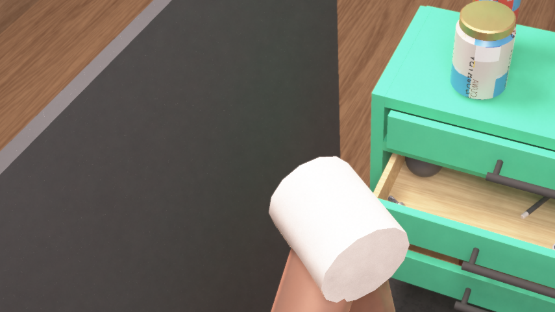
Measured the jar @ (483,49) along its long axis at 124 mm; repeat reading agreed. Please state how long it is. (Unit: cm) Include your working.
True size = 12.4 cm, as given
No estimate is needed, so the answer is 12.4 cm.
